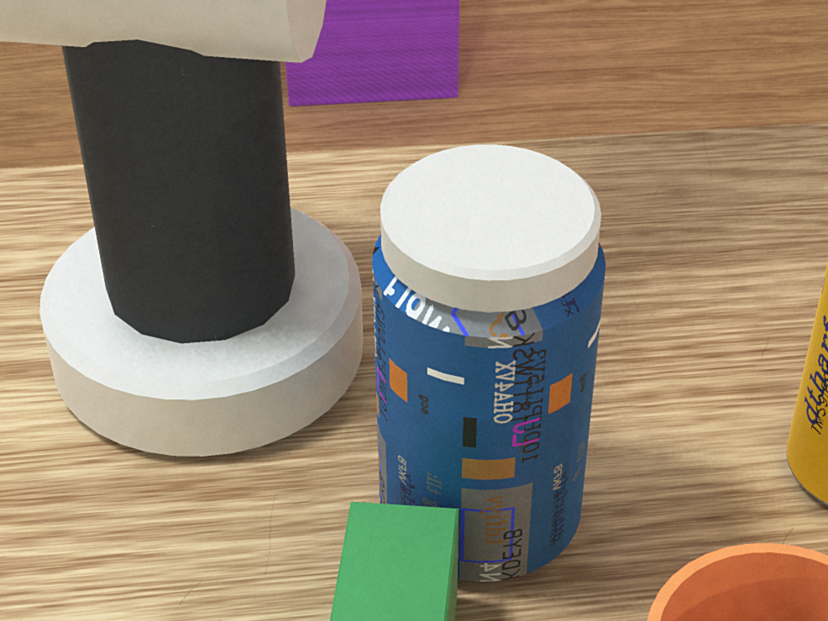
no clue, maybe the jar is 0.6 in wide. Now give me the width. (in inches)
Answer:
2.5
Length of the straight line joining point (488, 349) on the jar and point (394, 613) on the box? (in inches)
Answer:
3.1
